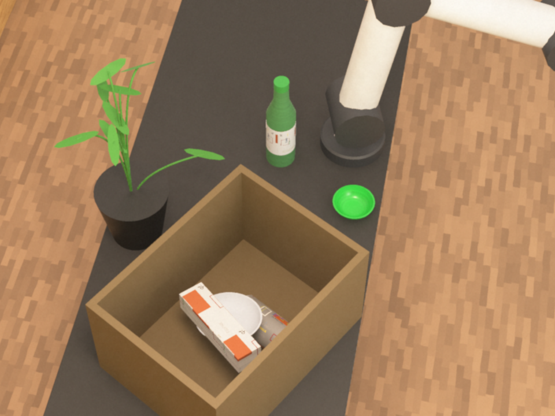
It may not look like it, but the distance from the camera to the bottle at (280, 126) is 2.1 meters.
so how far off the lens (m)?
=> 2.1 meters.
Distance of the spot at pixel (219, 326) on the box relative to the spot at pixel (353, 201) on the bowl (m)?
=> Straight line: 0.42 meters.
